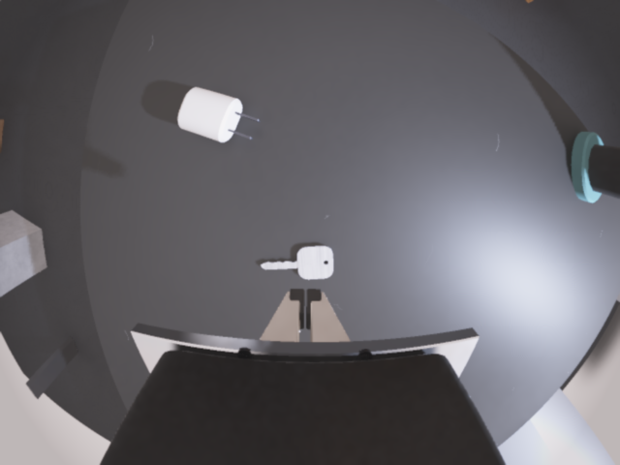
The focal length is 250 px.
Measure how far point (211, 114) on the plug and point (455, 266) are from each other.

23.2 centimetres

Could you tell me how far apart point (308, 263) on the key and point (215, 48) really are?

18.6 centimetres

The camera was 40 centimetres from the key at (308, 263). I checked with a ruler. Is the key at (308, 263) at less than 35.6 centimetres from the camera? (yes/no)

no

